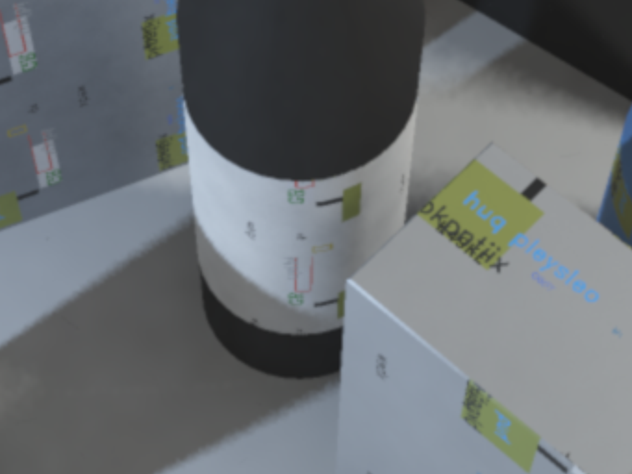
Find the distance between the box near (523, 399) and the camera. 0.529 m
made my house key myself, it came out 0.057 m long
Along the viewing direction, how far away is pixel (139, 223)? 0.749 m
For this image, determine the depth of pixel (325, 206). 0.601 m
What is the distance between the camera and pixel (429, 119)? 0.774 m
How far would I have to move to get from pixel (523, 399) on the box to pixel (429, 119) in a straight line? 0.263 m
